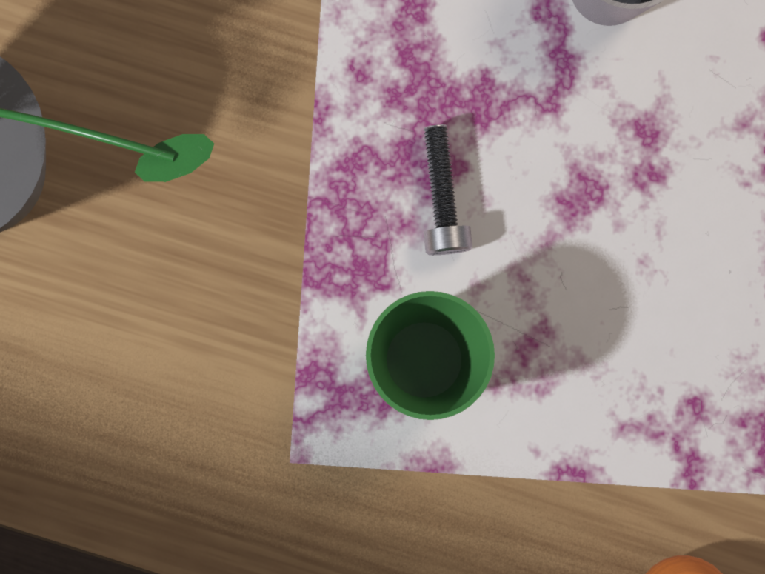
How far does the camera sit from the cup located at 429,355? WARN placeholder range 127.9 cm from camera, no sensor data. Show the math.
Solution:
Actual size ≈ 7.7 cm
Endpoints: (384, 309), (475, 400)
Size in the image = sqrt((475 - 384)^2 + (400 - 309)^2) = 129 px
Focal length ≈ 1770 px
Depth = focal length * actual size / size in the image = 1770 * 7.7 / 129 = 105.7 cm
